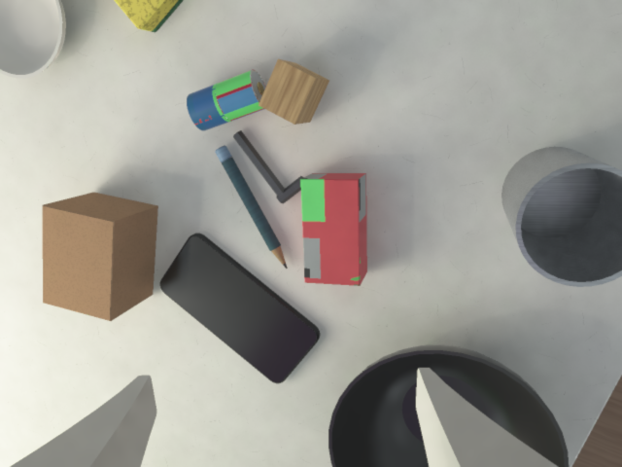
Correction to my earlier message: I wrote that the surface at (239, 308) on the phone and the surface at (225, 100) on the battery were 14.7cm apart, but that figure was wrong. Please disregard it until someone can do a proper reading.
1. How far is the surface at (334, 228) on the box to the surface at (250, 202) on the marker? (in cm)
8.8cm
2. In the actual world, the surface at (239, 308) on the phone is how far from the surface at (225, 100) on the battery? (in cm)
19.2cm
